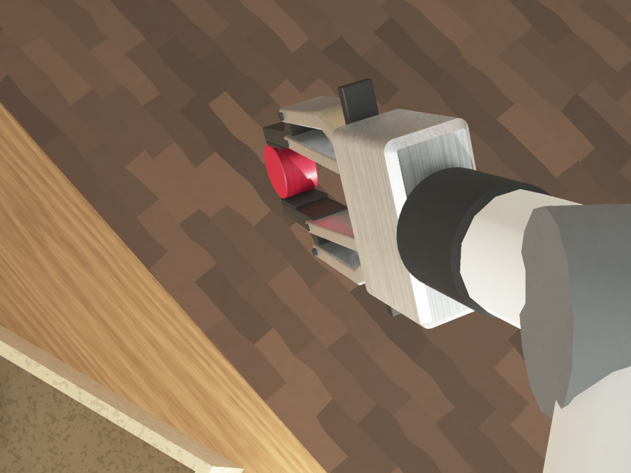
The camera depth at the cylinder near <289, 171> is 51 centimeters.
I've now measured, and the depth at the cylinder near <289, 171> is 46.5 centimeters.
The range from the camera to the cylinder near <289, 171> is 46.5 centimeters.
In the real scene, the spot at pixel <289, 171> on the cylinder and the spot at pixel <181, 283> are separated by 108.2 centimeters, point to point.
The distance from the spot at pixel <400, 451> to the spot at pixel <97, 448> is 81.9 centimeters.
